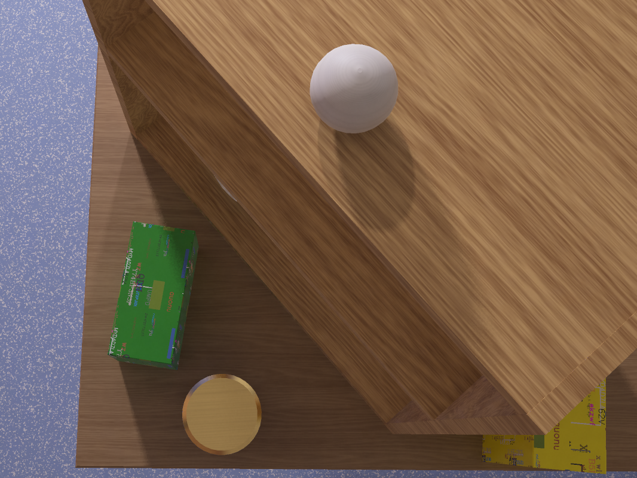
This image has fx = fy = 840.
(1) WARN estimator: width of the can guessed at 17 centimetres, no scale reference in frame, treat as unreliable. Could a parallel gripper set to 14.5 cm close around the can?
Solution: yep
